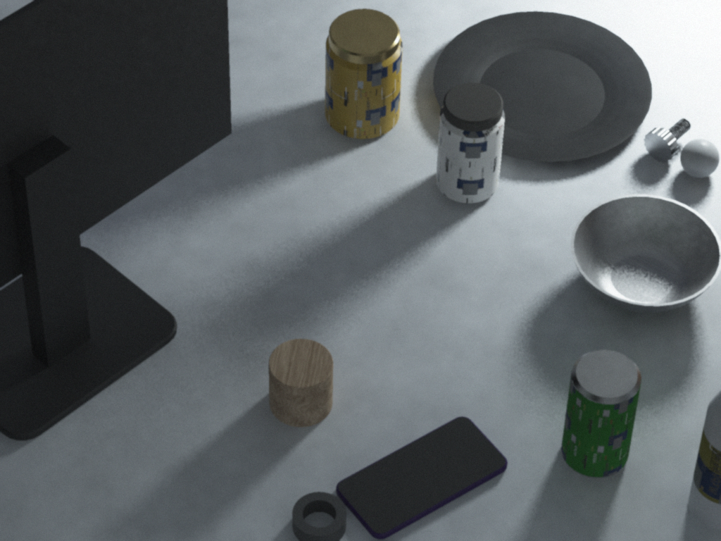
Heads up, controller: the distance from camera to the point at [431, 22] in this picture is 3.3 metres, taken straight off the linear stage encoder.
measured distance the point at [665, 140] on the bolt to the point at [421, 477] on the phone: 0.64 metres
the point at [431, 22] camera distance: 3.3 metres
